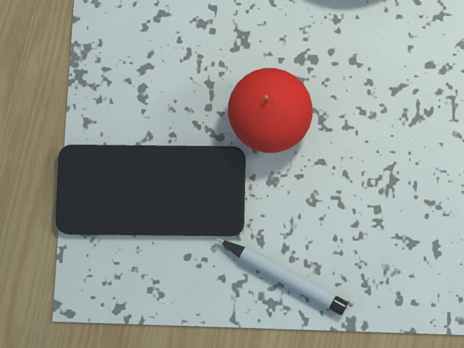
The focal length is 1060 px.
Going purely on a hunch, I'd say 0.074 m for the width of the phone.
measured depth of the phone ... 0.832 m
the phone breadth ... 0.071 m
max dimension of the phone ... 0.147 m
